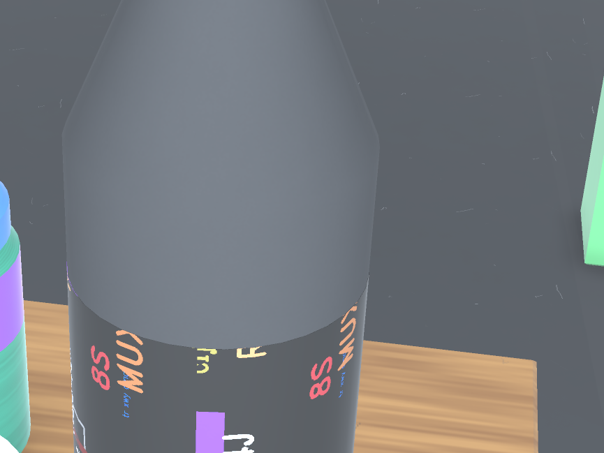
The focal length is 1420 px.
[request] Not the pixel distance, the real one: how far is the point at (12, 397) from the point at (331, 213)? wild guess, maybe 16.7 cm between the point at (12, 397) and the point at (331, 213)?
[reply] 21.4 cm.
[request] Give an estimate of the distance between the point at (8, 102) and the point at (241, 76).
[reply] 189.2 cm.
